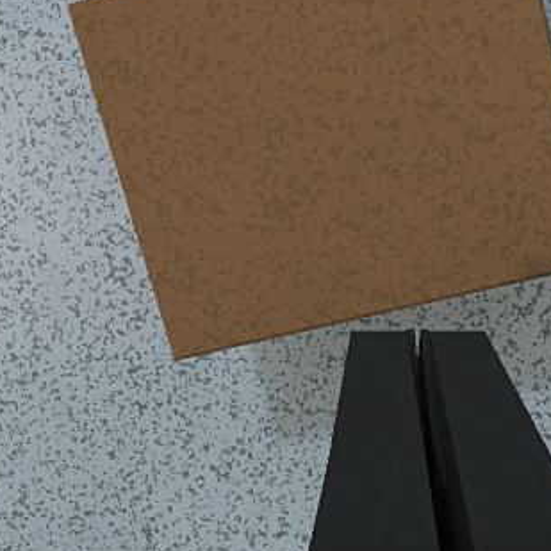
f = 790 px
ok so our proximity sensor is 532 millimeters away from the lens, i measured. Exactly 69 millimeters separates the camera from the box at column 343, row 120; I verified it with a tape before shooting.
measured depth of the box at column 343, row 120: 69 millimeters
